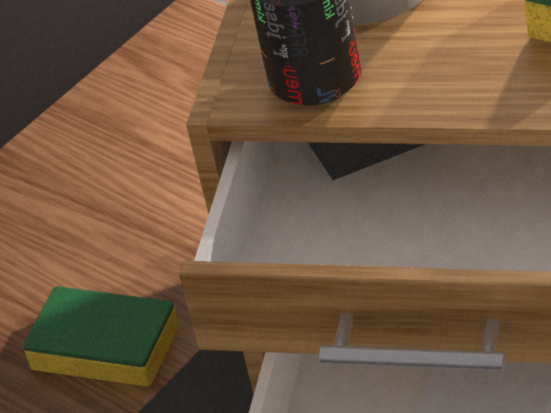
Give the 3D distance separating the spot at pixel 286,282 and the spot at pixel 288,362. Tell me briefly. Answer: Roughly 0.25 meters in a straight line.
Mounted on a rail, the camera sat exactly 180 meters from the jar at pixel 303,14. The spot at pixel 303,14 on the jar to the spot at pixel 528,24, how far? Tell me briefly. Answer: They're about 0.16 meters apart.
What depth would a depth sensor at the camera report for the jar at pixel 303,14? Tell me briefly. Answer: About 1.34 meters, going by the photo. Is 180 meters a typo?
